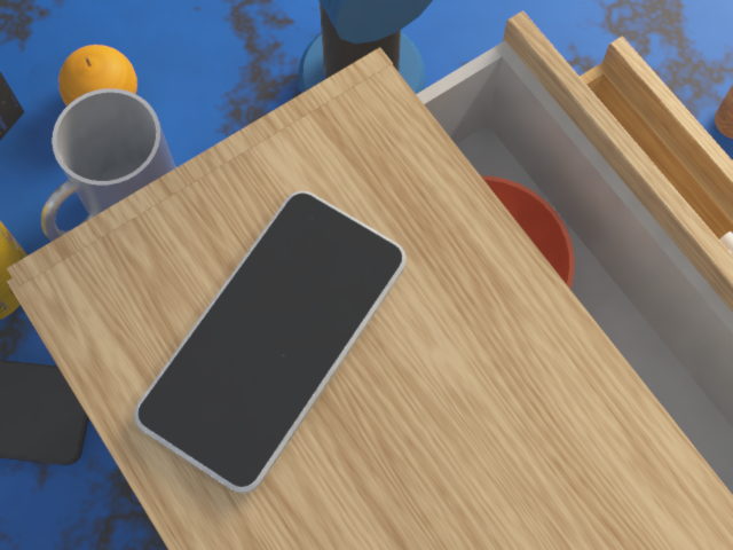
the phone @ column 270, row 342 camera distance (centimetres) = 55.7
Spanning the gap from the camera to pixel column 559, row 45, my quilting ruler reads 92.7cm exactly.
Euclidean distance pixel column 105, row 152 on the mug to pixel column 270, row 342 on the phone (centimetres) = 36.5
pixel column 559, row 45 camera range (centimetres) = 92.7
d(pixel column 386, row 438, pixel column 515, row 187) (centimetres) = 20.6
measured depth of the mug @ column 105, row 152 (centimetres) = 86.1
